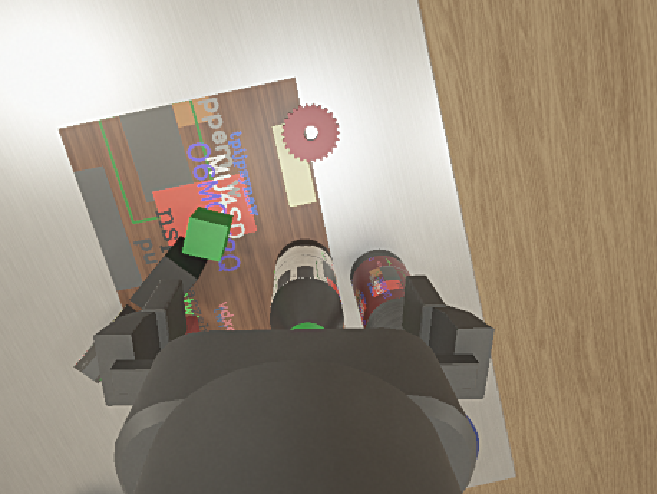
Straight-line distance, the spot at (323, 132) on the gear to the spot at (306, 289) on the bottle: 13.2 cm.
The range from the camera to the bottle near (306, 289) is 29.2 cm.
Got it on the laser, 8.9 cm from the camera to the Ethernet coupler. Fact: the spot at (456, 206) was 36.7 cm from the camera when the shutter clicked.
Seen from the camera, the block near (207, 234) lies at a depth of 32.7 cm.
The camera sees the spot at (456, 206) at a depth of 36.7 cm.
